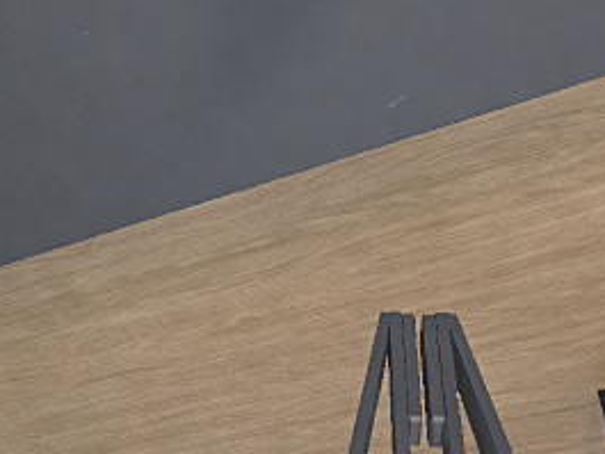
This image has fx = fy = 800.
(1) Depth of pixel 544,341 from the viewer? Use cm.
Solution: Measured from the camera, pixel 544,341 is 176.7 cm away.
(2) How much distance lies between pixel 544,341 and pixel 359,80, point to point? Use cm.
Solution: The 3D distance between pixel 544,341 and pixel 359,80 comes to 141.4 cm.
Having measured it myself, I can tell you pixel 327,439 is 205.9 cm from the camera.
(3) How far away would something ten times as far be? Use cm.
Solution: It works out to 2059 cm.
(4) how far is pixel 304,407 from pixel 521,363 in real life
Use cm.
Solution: The direct distance between pixel 521,363 and pixel 304,407 works out to 52.9 cm.
